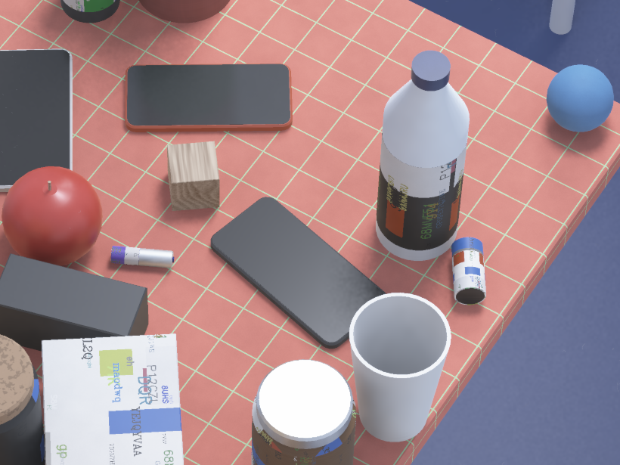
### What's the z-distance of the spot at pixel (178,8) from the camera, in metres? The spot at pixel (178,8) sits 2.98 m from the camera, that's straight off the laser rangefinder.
2.98 m

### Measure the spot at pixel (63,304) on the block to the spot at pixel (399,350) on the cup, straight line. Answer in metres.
0.31 m

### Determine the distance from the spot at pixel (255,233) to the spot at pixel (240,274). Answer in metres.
0.05 m

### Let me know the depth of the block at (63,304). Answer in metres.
2.73 m

